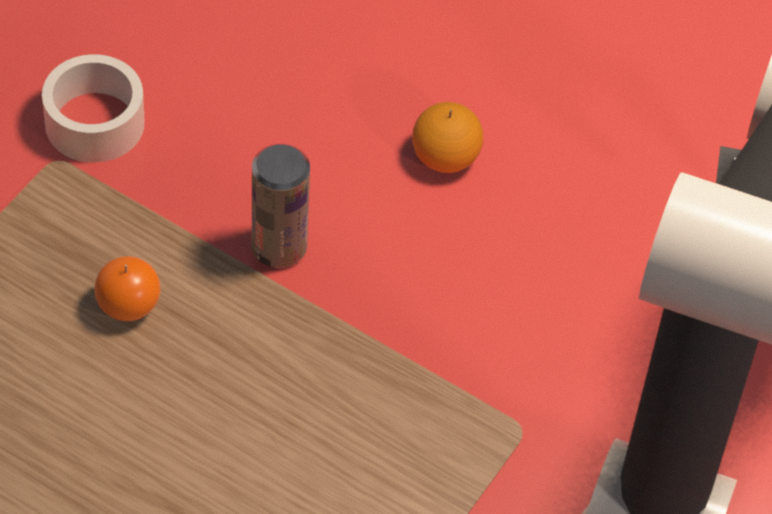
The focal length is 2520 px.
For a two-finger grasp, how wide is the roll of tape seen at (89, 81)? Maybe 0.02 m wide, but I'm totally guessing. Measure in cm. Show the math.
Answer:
Distance ≈ 241.6 cm
Opposite edges: (44, 113), (143, 103)
Apparent size = sqrt((143 - 44)^2 + (113 - 103)^2) = 100 px
True size = distance * apparent size / focal length = 241.6 * 100 / 2520 = 9.6 cm
